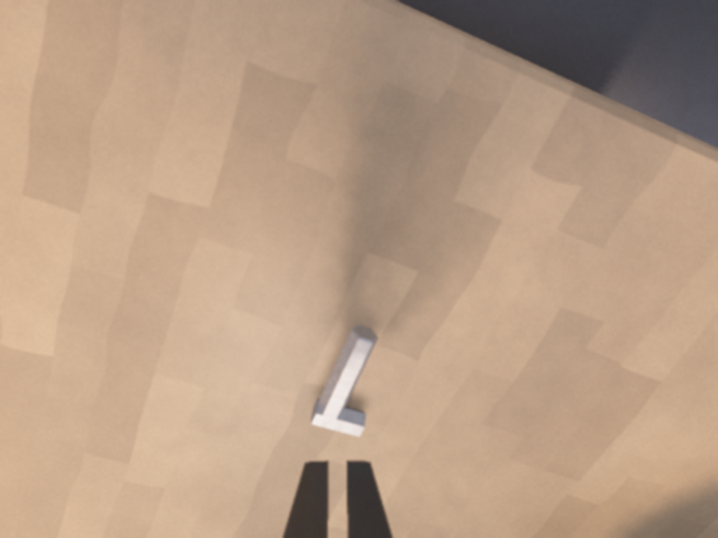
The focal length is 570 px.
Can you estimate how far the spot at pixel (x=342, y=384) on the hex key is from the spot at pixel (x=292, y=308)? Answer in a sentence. The segment joining the spot at pixel (x=342, y=384) on the hex key and the spot at pixel (x=292, y=308) has a length of 1 inch.
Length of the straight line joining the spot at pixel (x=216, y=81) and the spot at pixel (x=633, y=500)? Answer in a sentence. Between the spot at pixel (x=216, y=81) and the spot at pixel (x=633, y=500), the distance is 7.1 inches.
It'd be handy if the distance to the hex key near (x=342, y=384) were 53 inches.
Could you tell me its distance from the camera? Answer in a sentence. The camera is separated from the hex key near (x=342, y=384) by 6.1 inches.
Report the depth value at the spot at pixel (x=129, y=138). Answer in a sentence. The depth of the spot at pixel (x=129, y=138) is 5 inches.
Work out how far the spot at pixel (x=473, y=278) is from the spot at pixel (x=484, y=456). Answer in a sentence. Taking depth into account, the spot at pixel (x=473, y=278) and the spot at pixel (x=484, y=456) are 2.5 inches apart.
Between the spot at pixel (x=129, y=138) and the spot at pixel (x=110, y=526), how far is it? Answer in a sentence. A straight line from the spot at pixel (x=110, y=526) to the spot at pixel (x=129, y=138) would be 5.3 inches long.
